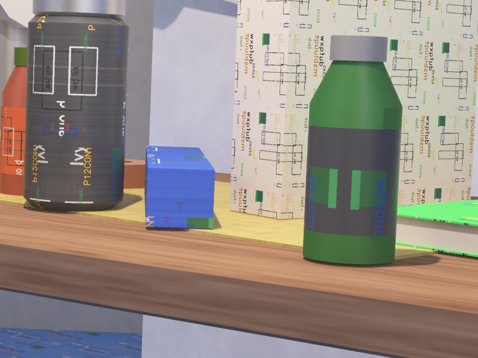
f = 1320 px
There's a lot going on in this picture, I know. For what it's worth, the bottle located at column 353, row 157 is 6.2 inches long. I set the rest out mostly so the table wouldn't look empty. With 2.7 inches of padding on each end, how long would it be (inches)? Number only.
11.6
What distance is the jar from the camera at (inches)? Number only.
45.6
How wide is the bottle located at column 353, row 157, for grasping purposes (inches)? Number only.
2.5
